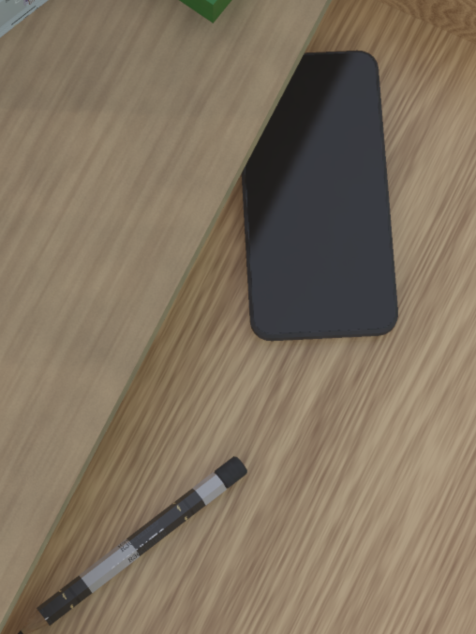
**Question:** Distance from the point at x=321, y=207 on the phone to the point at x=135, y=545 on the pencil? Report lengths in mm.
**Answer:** 192 mm

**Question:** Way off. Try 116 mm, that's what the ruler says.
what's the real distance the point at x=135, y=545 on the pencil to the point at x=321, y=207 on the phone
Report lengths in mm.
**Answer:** 116 mm

